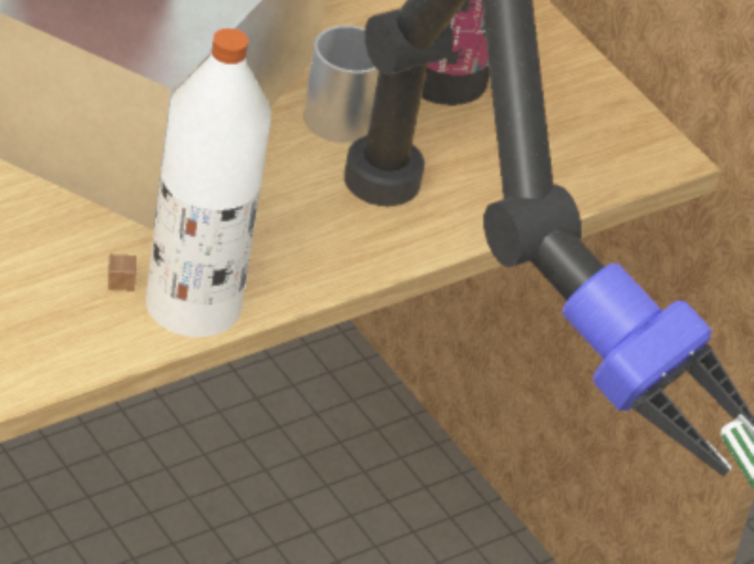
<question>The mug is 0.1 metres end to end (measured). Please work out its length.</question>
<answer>You said it's 0.1 metres.</answer>
